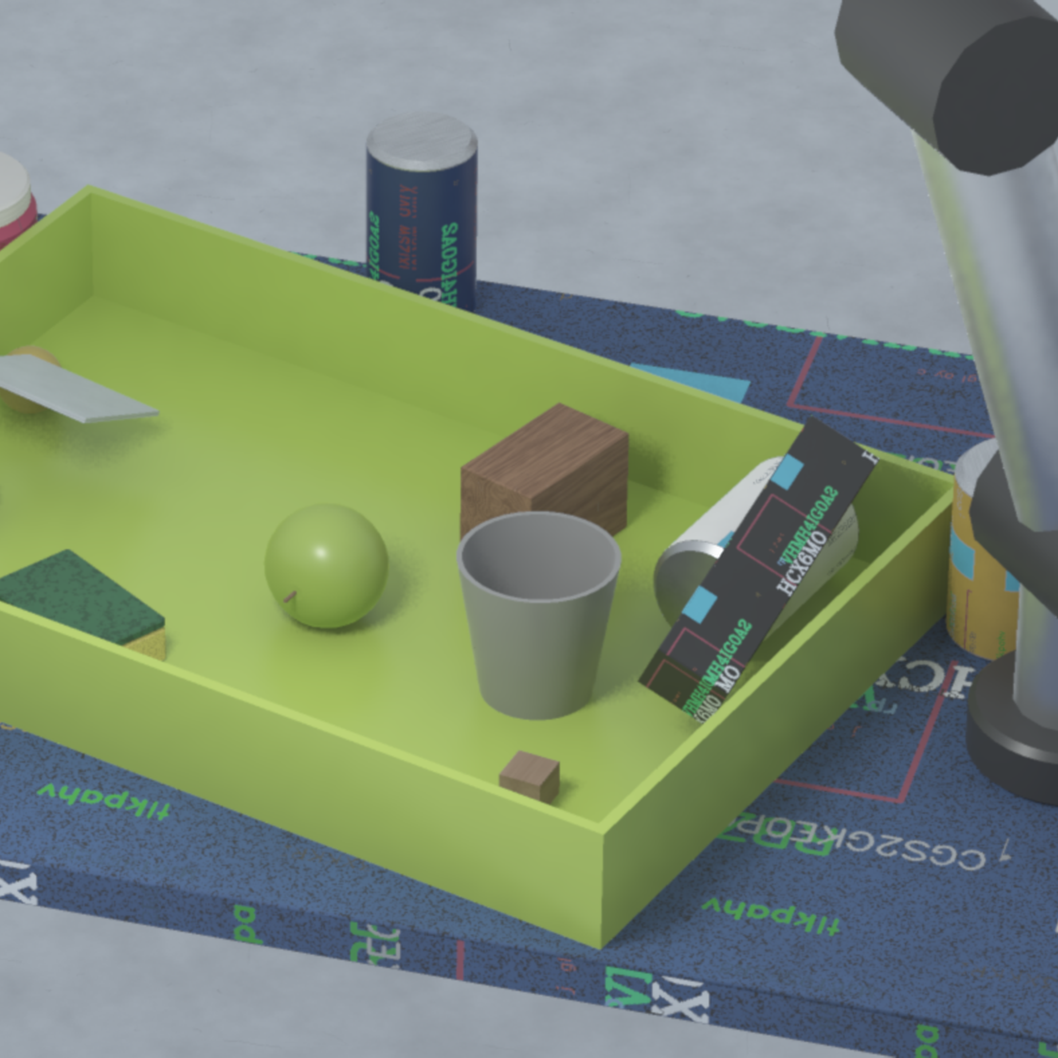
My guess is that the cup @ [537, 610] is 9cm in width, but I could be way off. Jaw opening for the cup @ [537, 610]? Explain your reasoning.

Distance from the camera: about 401.1 cm
Endpoints: (463, 599), (606, 630)
Size in the image = sqrt((606 - 463)^2 + (630 - 599)^2) = 146 px
Focal length: about 7340 px
Physical size = distance from the camera * size in the image / focal length = 401.1 * 146 / 7340 = 8.0 cm
